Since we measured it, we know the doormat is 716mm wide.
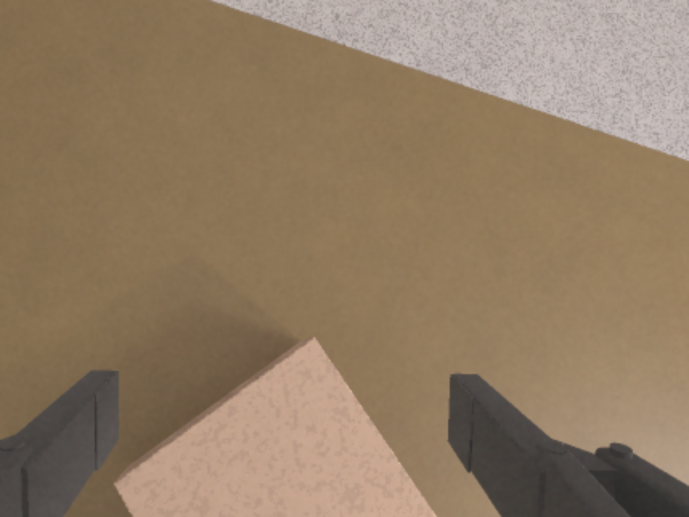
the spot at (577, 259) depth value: 453mm
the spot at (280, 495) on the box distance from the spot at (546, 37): 1686mm
